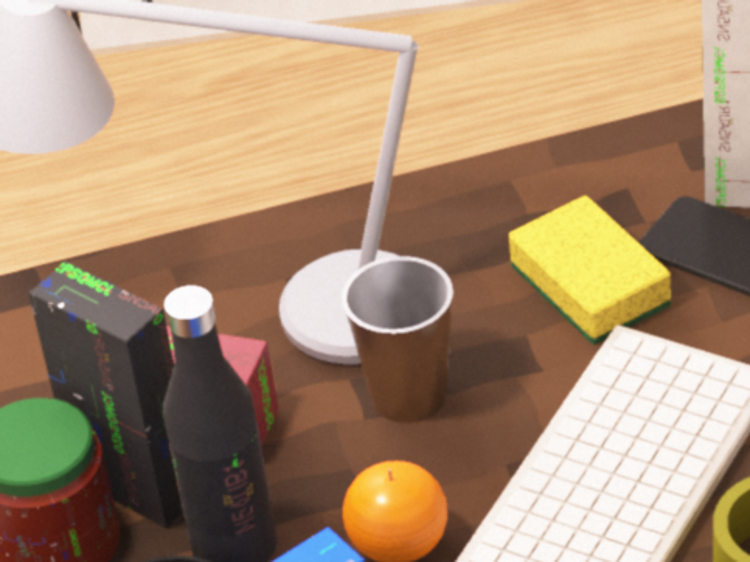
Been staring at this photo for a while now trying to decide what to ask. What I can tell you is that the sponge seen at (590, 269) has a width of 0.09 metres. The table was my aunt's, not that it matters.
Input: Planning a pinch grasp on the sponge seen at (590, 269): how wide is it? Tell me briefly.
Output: 0.09 metres wide.
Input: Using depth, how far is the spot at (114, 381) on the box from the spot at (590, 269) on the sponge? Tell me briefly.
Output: Straight line: 0.45 metres.
